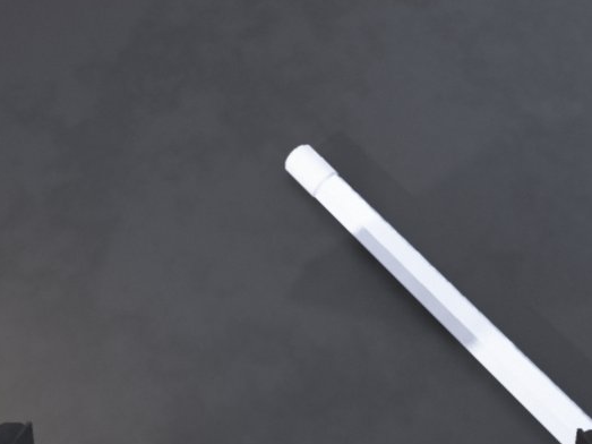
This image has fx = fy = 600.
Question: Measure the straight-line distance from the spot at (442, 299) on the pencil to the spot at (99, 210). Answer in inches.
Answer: 4

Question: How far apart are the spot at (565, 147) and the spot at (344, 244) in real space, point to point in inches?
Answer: 3

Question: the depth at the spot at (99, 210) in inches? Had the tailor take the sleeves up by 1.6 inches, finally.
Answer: 7

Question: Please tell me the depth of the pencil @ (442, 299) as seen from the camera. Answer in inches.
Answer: 6

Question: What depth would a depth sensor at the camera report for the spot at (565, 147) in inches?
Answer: 7

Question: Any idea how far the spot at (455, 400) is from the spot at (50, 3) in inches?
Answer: 7

